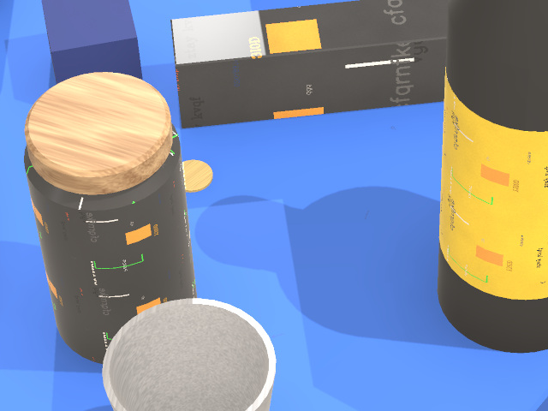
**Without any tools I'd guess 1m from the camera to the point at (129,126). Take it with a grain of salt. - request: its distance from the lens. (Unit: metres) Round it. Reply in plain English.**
0.82m from the camera.

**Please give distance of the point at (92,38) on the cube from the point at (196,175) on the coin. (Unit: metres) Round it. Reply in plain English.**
roughly 0.09m

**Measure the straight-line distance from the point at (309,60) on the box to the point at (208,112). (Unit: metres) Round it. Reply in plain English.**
That's roughly 0.06m.

